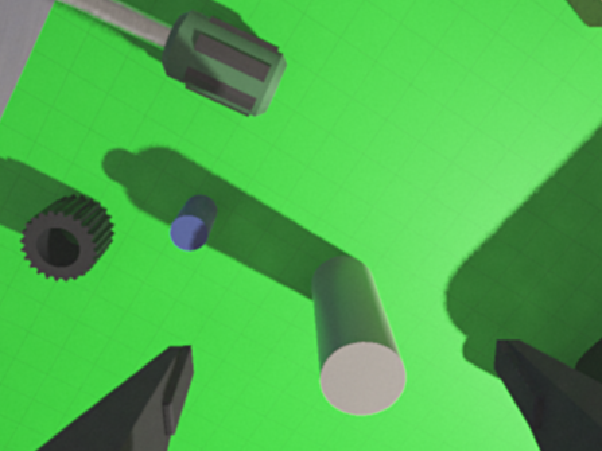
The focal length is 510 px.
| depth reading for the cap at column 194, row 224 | 18.9 centimetres |
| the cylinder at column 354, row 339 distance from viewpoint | 16.4 centimetres |
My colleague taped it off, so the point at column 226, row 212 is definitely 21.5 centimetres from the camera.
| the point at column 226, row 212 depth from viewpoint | 21.5 centimetres |
